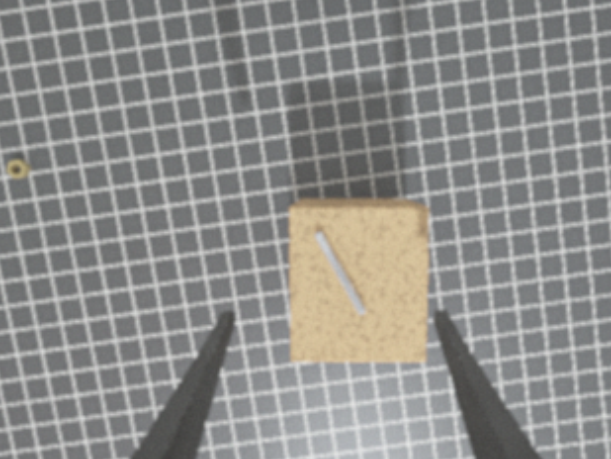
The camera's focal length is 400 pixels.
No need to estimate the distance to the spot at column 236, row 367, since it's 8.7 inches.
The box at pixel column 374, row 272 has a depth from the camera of 6.1 inches.
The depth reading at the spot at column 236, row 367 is 8.7 inches.
